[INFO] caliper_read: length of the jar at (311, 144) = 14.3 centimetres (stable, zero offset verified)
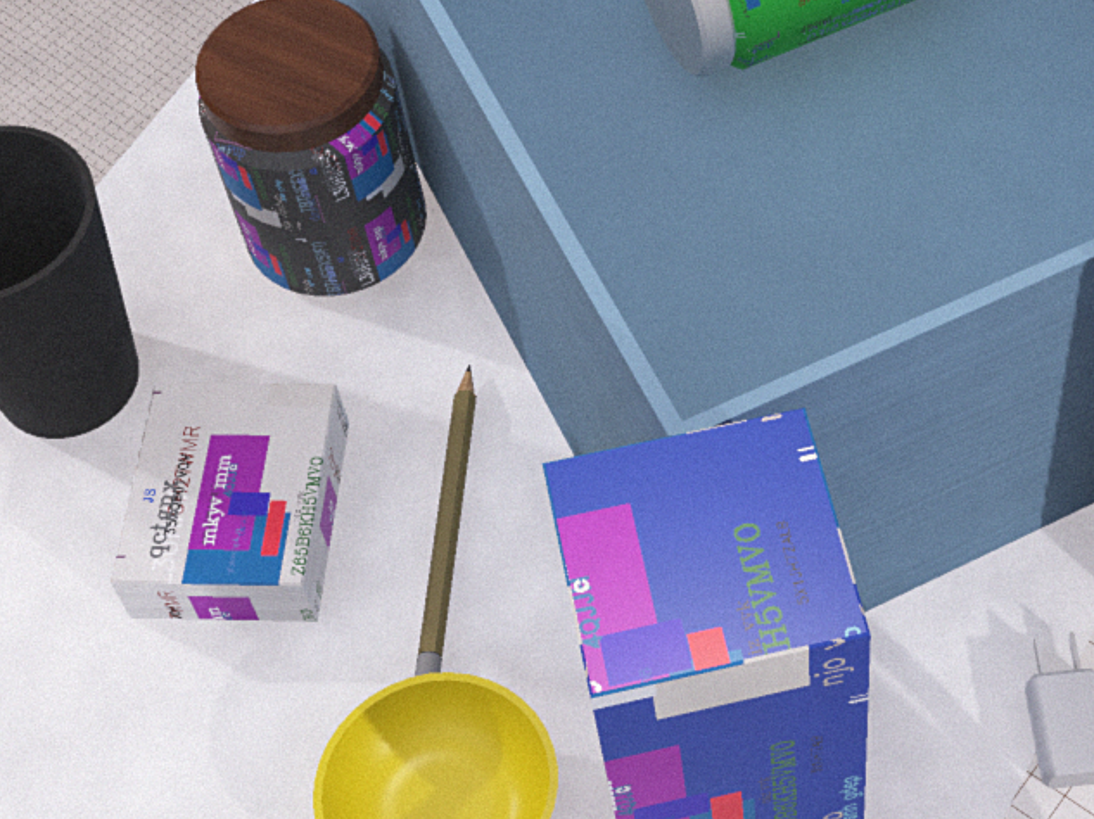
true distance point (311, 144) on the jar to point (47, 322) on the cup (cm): 13.4
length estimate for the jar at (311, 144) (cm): 14.3
